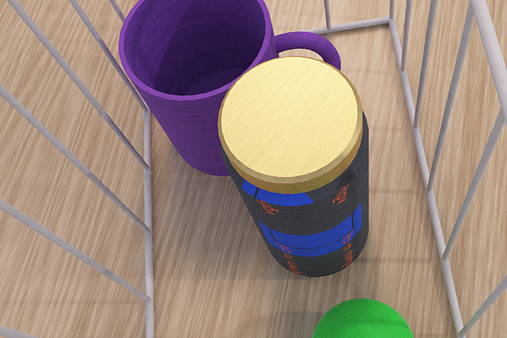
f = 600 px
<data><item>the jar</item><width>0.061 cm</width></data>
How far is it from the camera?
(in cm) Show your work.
0.061 cm can't be right, so I'll go by the picture.
True size ≈ 6.1 cm
Edges: (232, 178), (368, 155)
Size in pixels = √((368 - 232)² + (178 - 155)²) = 138 px
Depth = focal length · true size / size in pixels = 600 · 6.1 / 138 = 26.5 cm
